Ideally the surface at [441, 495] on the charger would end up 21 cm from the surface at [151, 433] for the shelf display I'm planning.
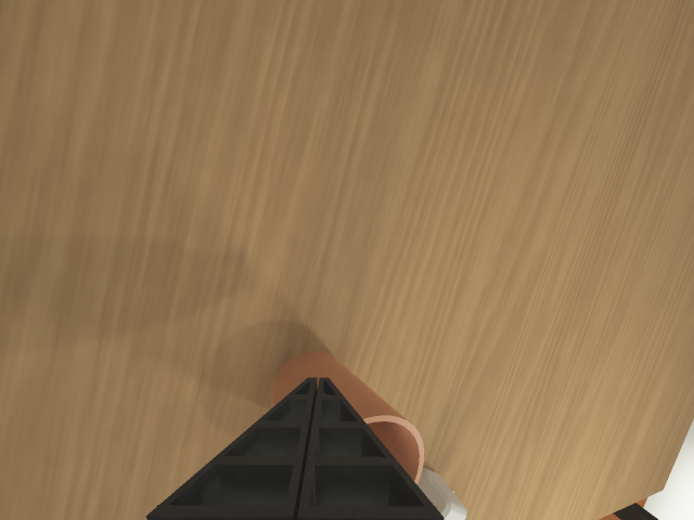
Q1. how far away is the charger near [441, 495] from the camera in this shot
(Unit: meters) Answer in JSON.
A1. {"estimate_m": 0.24}

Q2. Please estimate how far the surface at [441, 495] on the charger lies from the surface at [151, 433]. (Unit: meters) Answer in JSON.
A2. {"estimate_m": 0.232}

